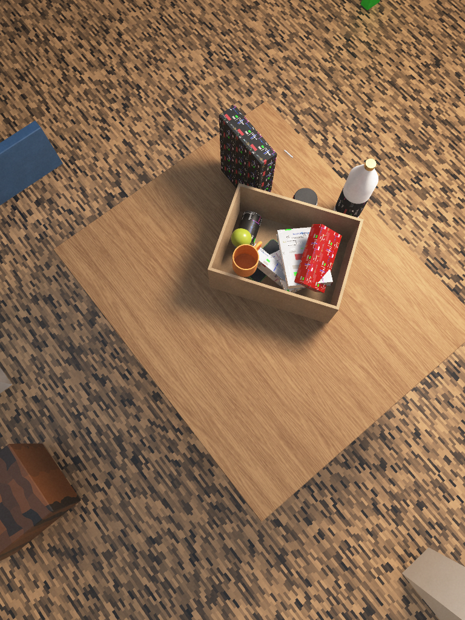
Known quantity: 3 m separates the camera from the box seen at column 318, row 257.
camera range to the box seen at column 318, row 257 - 3 m
